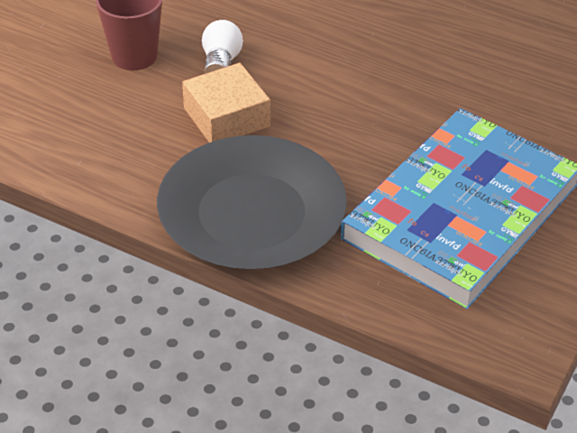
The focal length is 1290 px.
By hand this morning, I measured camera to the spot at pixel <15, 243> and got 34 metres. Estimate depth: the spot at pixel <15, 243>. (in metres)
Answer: It looks closer to 2.197 metres, so I'd double-check that 34 metres.
